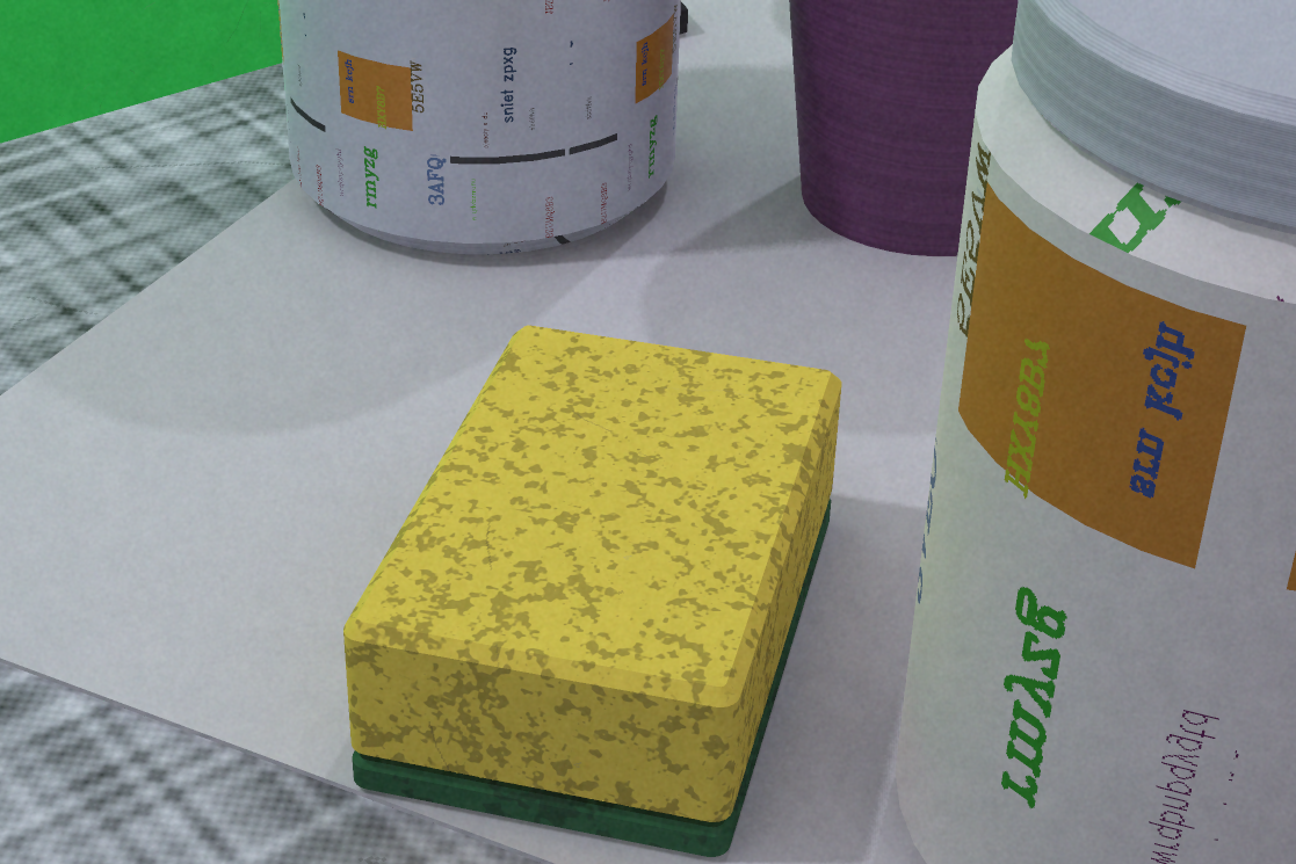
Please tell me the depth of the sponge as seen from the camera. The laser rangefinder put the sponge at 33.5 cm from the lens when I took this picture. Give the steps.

Distance = 33.5 cm (given)
There's nothing to calculate: the depth is 33.5 cm.
